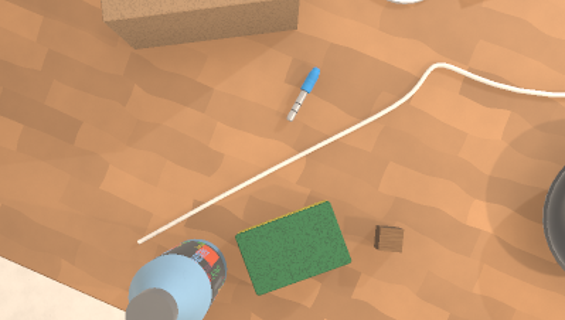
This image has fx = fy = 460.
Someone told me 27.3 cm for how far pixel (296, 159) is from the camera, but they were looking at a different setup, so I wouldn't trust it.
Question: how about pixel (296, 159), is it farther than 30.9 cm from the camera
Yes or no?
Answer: yes

